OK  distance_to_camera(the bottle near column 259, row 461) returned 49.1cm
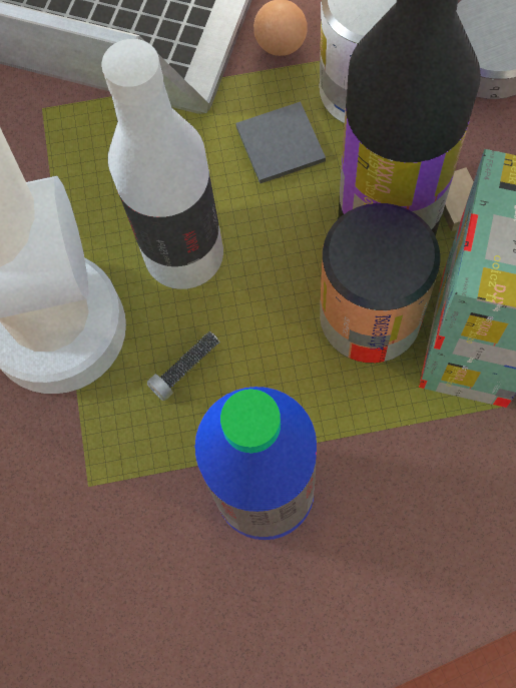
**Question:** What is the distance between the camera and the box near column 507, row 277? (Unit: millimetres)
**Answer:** 508 millimetres

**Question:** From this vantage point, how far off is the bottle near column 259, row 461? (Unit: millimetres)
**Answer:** 491 millimetres

